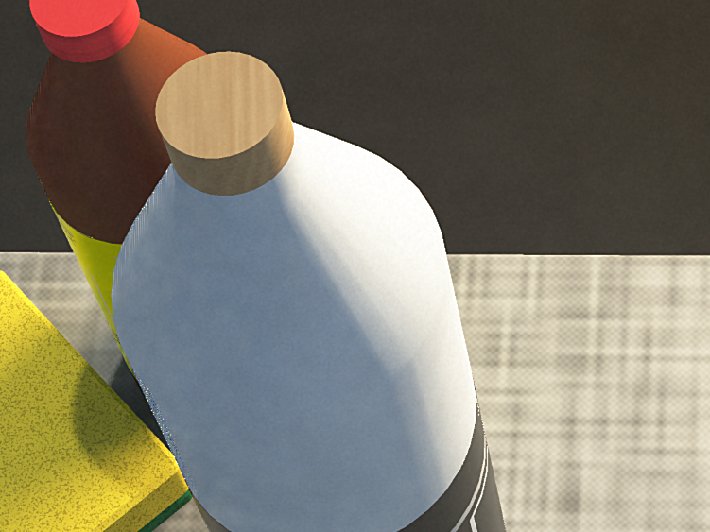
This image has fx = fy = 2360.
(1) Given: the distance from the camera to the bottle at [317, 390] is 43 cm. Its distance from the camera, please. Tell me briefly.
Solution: 43 cm, going by the figure you gave.
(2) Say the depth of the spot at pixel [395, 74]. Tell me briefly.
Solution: 140 cm from the camera.
